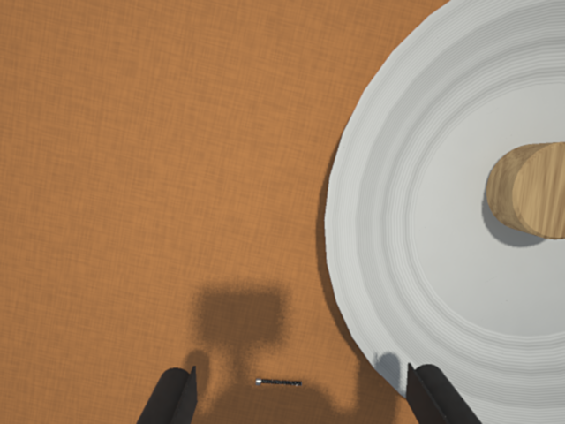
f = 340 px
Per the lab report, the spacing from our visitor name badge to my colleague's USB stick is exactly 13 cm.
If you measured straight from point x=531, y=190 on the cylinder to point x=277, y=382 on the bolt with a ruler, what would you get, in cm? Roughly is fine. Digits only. 17
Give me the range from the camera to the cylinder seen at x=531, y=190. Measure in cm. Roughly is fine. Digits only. 16
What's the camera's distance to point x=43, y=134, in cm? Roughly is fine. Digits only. 18
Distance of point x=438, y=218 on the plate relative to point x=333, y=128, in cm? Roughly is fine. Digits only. 7
